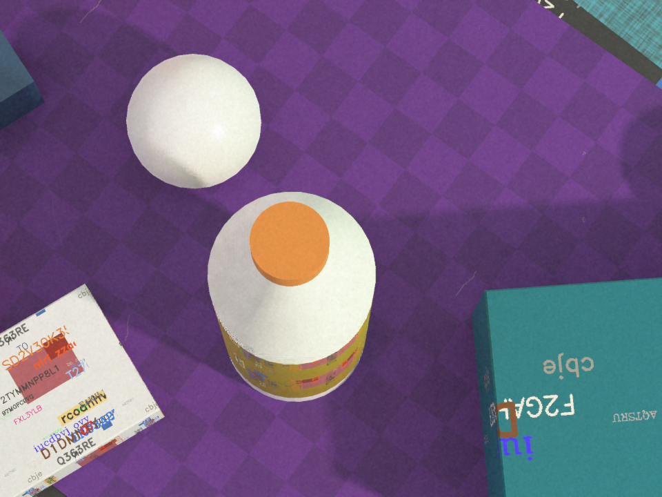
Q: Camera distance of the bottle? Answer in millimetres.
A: The depth is 713 mm.
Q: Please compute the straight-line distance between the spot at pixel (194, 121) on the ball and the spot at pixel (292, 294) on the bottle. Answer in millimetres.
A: Roughly 168 mm in a straight line.
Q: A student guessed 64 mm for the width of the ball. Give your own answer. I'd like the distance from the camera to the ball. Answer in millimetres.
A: Somewhere near 854 mm.
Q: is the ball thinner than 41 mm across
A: No.
